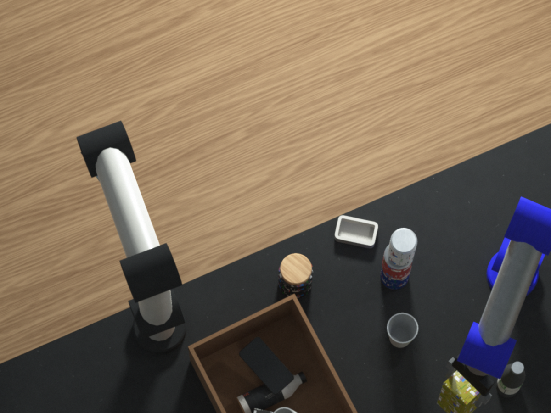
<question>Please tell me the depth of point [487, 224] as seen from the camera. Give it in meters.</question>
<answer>5.61</answer>
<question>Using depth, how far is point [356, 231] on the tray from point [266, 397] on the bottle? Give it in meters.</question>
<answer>0.51</answer>
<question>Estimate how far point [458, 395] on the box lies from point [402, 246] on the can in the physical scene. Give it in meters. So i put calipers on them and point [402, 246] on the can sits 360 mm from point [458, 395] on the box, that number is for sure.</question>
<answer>0.36</answer>
